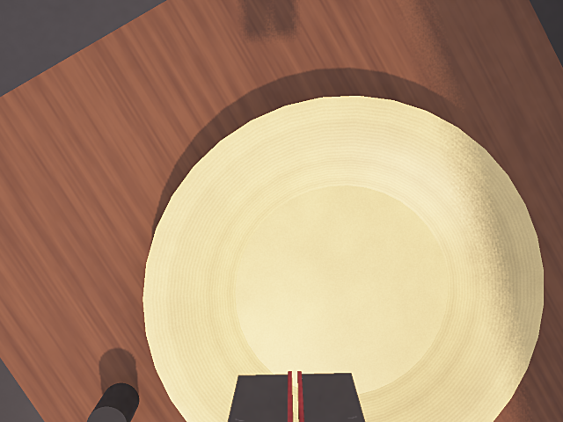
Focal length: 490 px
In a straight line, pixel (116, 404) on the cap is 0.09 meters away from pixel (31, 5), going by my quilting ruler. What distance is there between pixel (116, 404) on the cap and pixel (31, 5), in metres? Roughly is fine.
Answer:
0.09 meters
